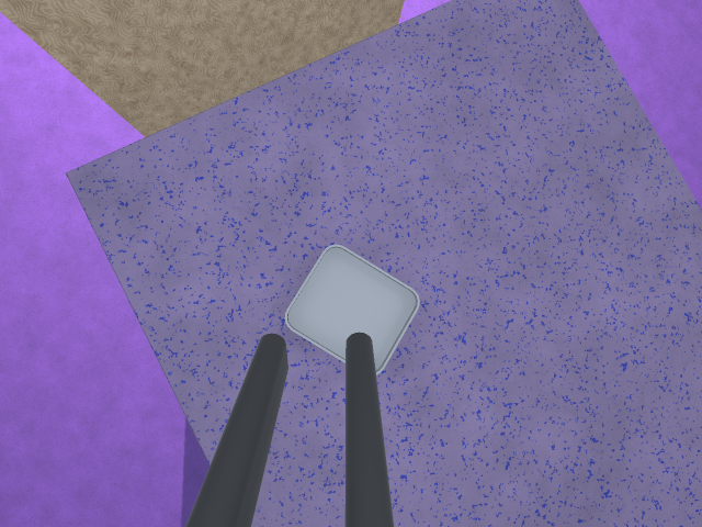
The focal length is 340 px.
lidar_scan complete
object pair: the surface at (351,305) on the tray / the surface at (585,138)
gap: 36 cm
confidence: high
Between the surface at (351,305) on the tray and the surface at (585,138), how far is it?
36 cm
